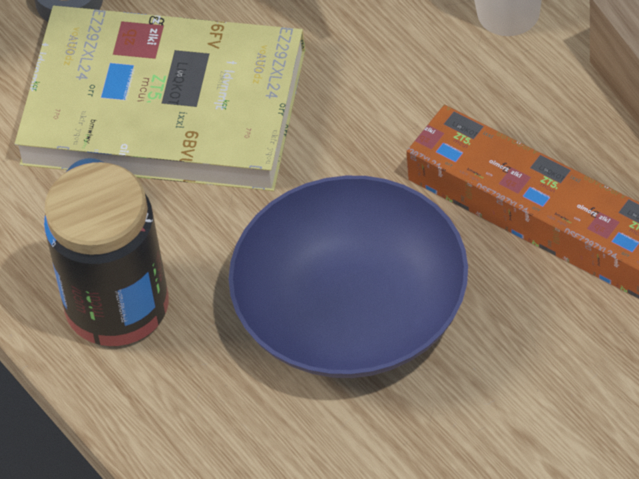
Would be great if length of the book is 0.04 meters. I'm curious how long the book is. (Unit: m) approximately 0.19 m
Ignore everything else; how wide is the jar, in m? approximately 0.07 m
